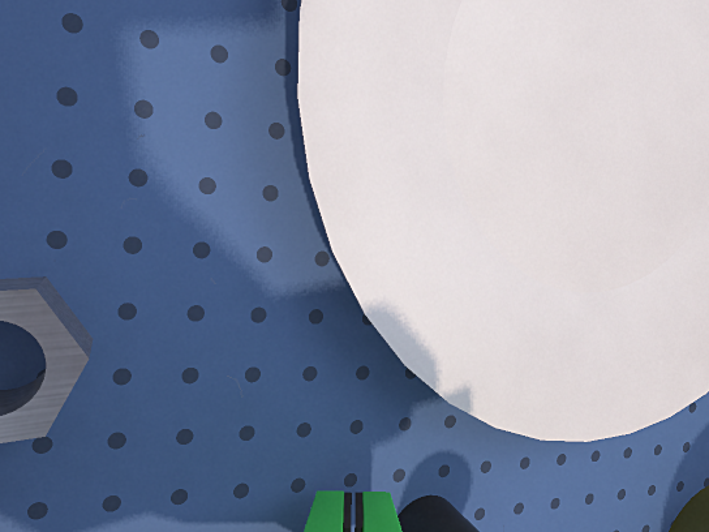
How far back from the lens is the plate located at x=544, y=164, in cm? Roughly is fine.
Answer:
18
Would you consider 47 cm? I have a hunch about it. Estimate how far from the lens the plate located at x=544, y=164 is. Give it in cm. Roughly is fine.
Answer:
18
